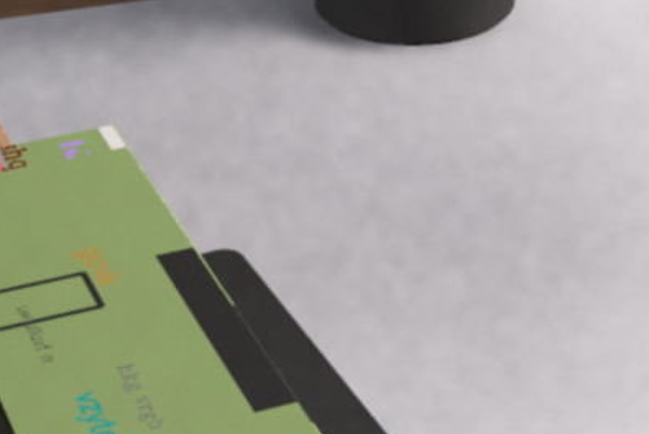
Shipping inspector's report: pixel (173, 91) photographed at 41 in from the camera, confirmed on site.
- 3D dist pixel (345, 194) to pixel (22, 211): 18 in
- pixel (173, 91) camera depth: 41 in
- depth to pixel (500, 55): 42 in
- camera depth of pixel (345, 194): 37 in
